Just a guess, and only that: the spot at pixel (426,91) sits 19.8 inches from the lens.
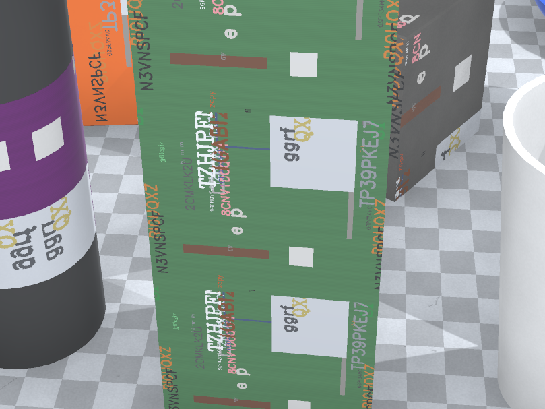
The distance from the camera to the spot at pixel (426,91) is 19.1 inches.
